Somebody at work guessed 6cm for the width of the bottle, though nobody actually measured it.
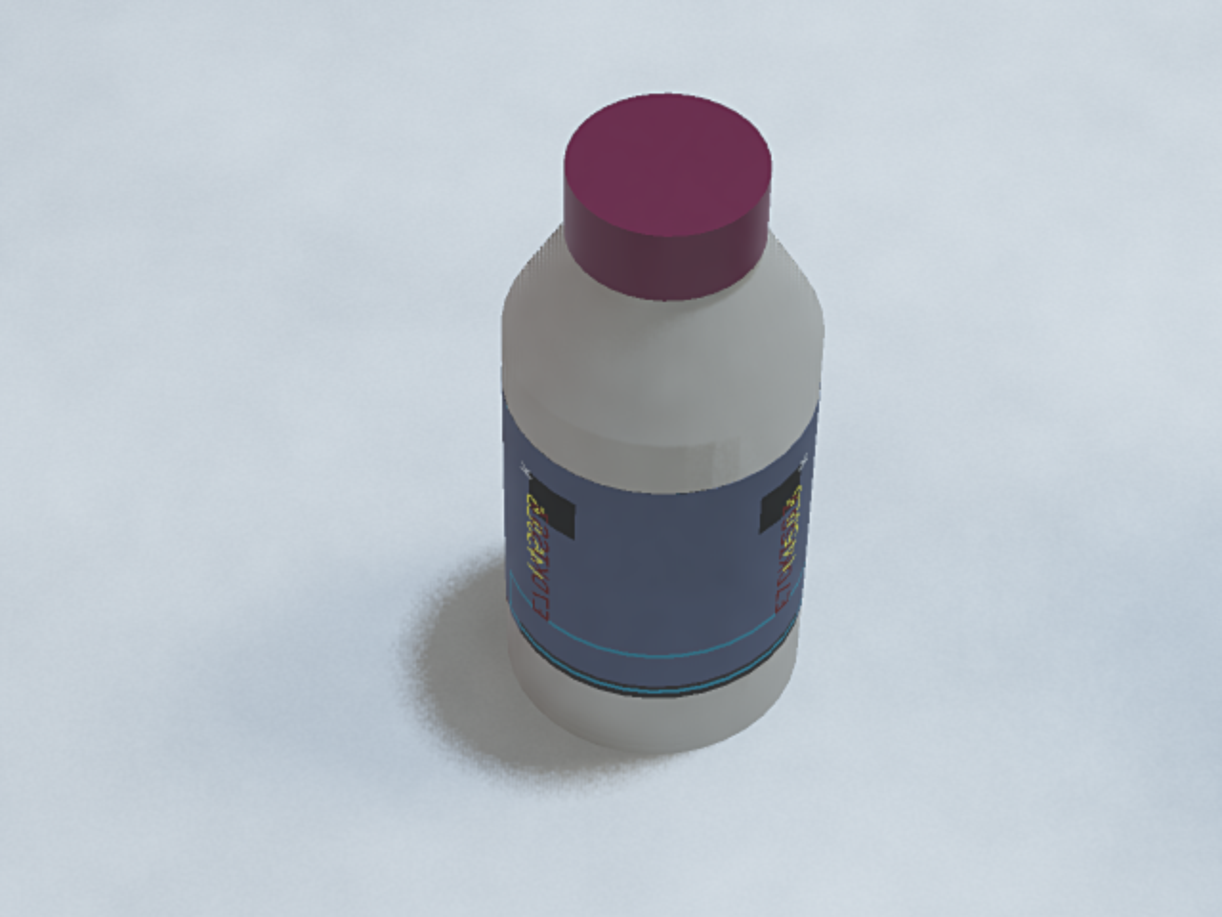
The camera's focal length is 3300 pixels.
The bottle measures 5cm across.
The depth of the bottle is 48cm.
